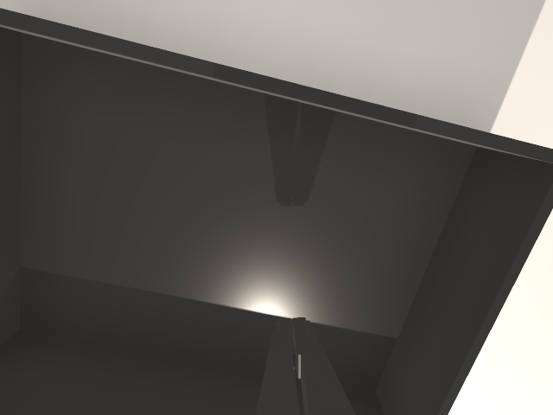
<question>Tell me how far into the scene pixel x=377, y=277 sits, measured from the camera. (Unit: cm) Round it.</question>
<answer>23</answer>
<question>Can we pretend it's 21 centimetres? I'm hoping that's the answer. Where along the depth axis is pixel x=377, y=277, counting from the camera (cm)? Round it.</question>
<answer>23</answer>
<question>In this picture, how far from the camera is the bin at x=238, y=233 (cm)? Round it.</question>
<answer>22</answer>
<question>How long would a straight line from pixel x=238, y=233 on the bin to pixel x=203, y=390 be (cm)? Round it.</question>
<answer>11</answer>
